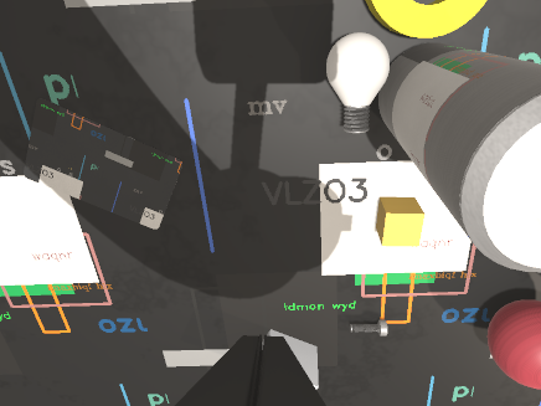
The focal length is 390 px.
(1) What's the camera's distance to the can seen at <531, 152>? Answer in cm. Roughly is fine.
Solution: Maybe 9 centimetres.
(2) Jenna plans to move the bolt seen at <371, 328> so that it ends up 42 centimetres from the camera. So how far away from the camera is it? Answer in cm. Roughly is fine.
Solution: That's 28 centimetres.
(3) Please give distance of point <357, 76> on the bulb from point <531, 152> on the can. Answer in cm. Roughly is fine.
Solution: Approximately 11 centimetres.
